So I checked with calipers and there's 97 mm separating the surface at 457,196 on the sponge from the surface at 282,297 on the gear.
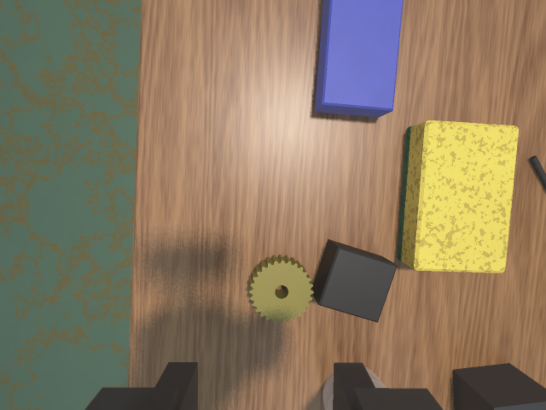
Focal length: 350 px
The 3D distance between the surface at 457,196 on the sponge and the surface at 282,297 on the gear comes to 97 mm.
